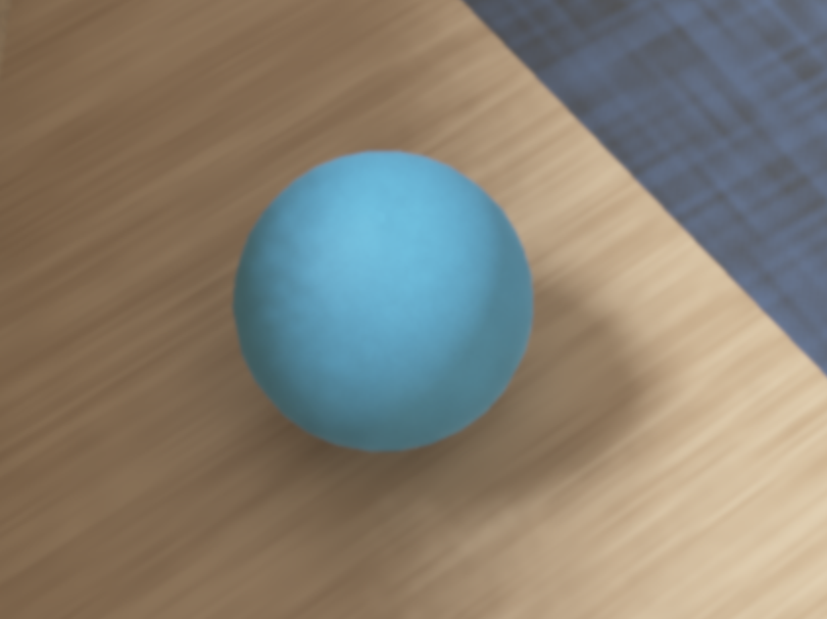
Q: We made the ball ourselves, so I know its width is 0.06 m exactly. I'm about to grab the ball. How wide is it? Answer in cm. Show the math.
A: Actual span = 6.0 cm, as given
No estimate is needed, so the answer is 6.0 cm.
